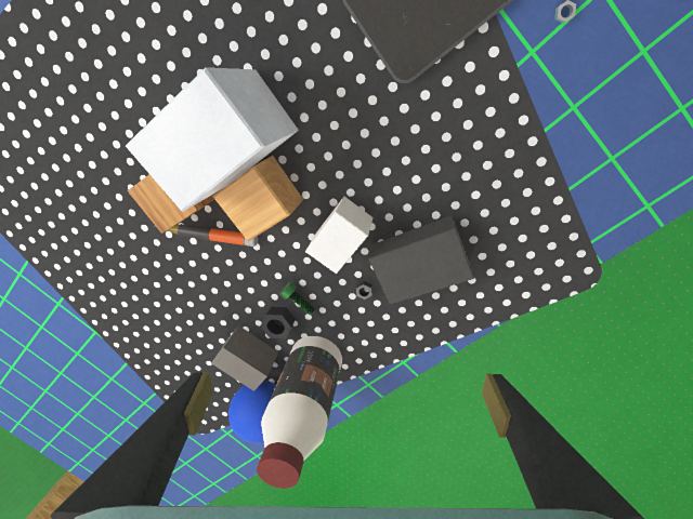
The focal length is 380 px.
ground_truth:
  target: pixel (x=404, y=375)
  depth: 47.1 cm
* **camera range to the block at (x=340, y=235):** 34.7 cm
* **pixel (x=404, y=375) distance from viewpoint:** 47.1 cm
